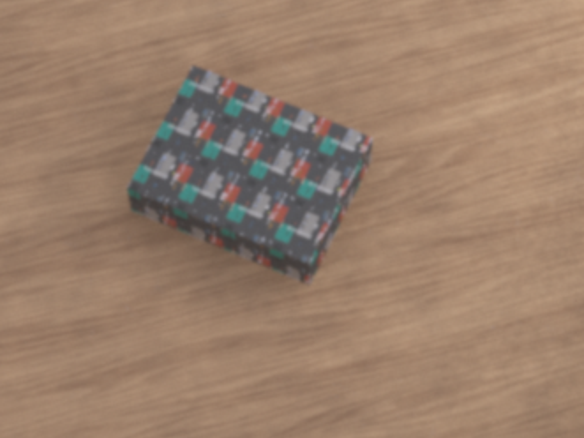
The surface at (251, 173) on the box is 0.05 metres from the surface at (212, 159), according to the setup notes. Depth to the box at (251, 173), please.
2.64 metres

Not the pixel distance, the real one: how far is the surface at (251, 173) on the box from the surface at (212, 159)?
0.05 metres

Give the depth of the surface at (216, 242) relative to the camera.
2.66 metres

